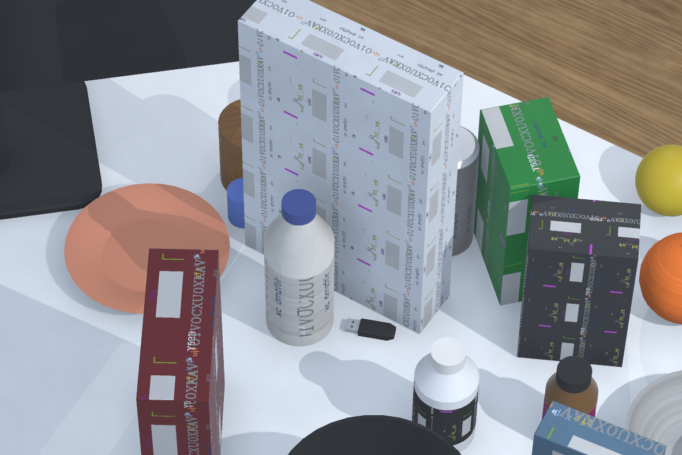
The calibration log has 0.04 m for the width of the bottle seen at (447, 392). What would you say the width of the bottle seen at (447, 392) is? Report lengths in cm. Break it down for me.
Real size = 4.0 cm (your figure)
So the width is 4.0 cm.
